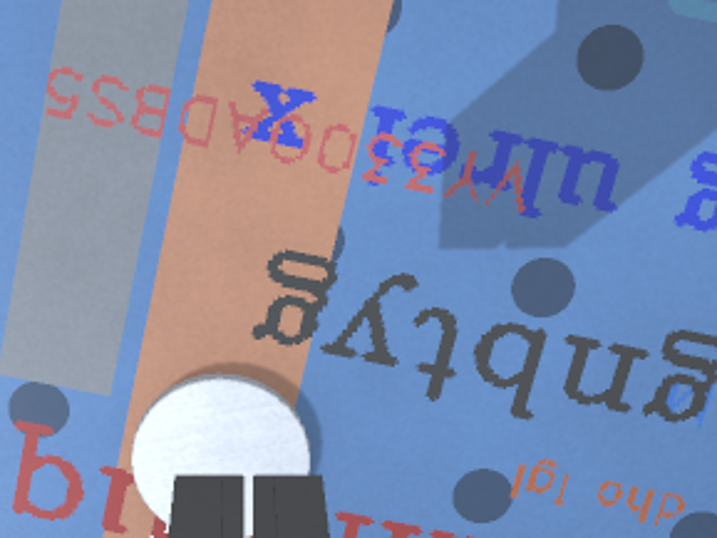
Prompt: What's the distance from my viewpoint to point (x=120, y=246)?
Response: 15.3 centimeters.

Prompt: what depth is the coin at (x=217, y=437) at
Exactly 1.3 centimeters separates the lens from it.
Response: It looks closer to 16.1 centimeters, so I'd double-check that 1.3 centimeters.

